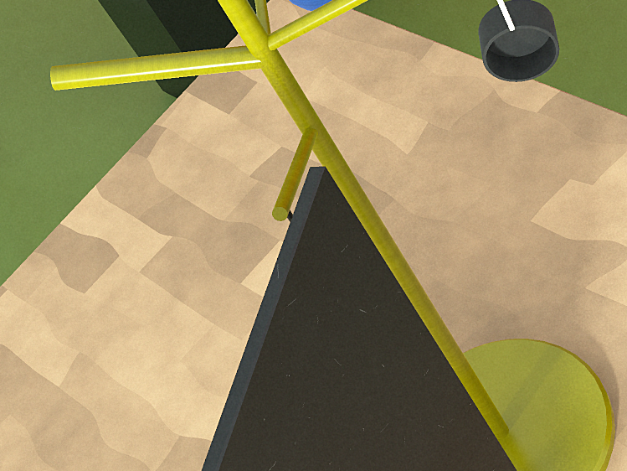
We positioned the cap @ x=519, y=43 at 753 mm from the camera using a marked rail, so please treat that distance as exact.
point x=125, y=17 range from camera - 2499 mm
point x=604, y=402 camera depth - 999 mm
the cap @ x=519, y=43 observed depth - 753 mm
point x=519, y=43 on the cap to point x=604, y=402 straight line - 340 mm
